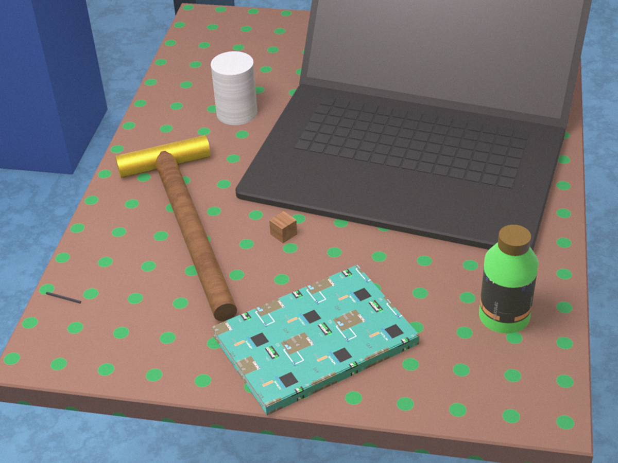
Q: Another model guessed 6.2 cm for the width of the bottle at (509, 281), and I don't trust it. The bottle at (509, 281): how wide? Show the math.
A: Depth ~ 100.9 cm
Edge pixels: (483, 275), (535, 282)
Size in the image = sqrt((535 - 483)**2 + (282 - 275)**2) = 52 px
Focal length ~ 1050 px
Physical size = depth * size in the image / focal length = 100.9 * 52 / 1050 = 5.0 cm
